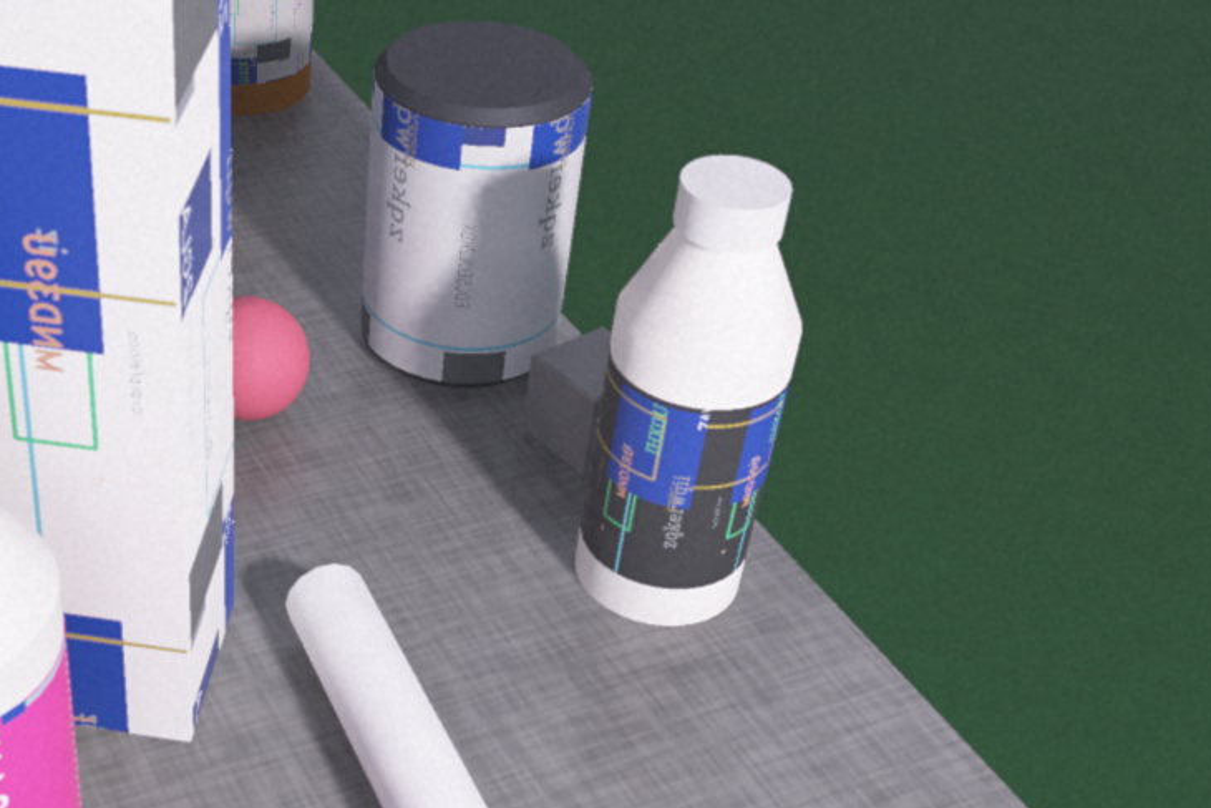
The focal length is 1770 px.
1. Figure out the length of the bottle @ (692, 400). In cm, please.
14.5 cm
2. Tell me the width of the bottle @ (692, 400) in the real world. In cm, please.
5.1 cm
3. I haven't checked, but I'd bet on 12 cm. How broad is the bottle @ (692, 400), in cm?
5.1 cm
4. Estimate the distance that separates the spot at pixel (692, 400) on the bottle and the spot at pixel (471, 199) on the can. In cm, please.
13.2 cm
